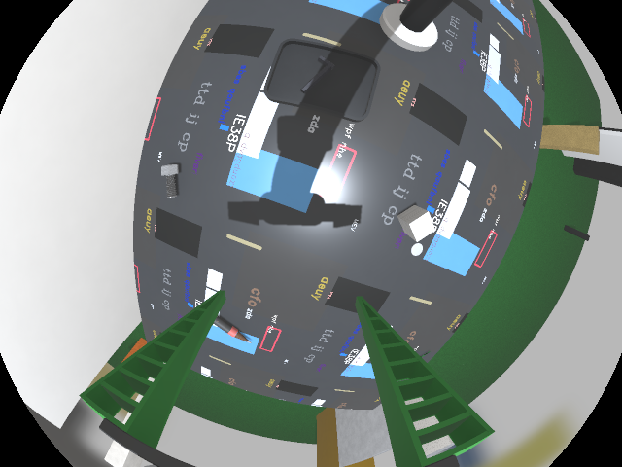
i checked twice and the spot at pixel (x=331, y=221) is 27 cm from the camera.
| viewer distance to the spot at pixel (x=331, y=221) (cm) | 27 |
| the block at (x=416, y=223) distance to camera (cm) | 23 |
